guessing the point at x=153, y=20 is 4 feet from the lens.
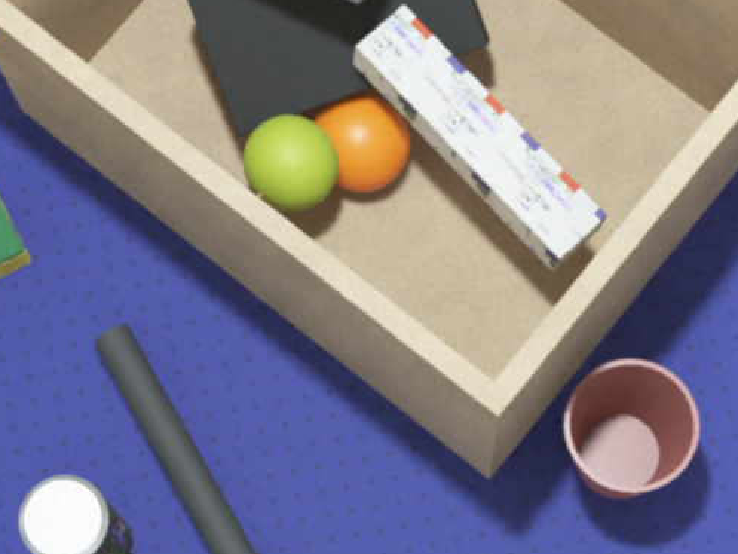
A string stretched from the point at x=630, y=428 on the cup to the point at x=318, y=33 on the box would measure 1.1 feet.
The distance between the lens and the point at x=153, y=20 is 5.4 feet.
